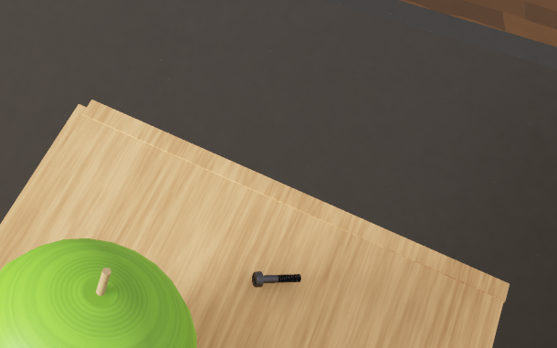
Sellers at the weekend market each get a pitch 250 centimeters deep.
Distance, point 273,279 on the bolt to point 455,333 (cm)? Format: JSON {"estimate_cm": 7.1}
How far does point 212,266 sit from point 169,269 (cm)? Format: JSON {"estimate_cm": 1.6}
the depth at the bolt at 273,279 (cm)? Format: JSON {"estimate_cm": 47.4}
